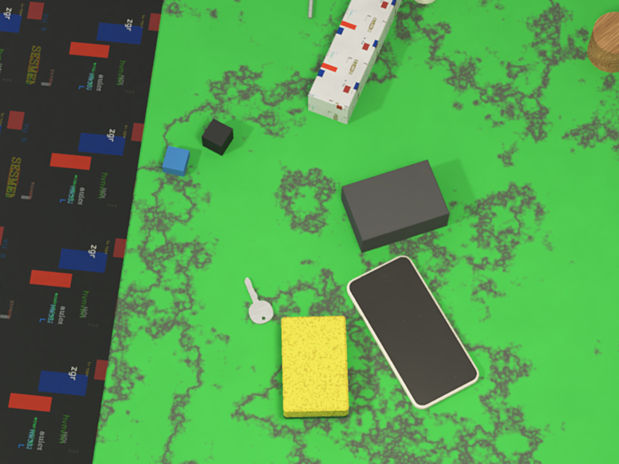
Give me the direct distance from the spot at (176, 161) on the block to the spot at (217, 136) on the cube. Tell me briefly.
Somewhere around 0.05m.

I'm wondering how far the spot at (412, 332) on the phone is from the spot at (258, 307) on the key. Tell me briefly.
Straight line: 0.16m.

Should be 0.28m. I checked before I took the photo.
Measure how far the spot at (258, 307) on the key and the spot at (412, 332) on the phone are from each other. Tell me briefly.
Straight line: 0.28m.

